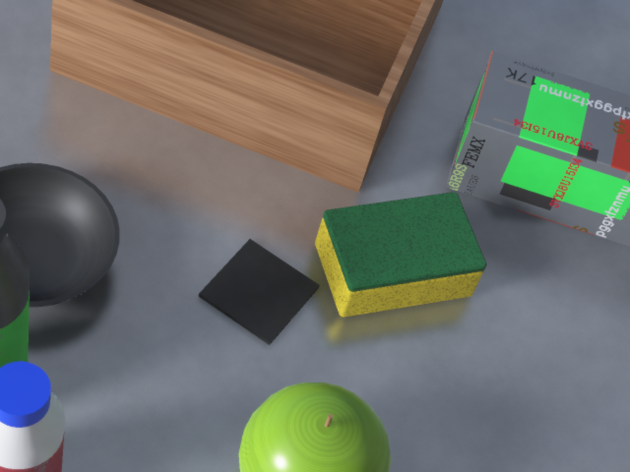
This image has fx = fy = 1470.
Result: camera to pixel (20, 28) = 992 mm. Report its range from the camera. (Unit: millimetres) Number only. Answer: 992
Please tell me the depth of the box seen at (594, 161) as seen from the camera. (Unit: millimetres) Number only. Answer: 918
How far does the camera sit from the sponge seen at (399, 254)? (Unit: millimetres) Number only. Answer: 893
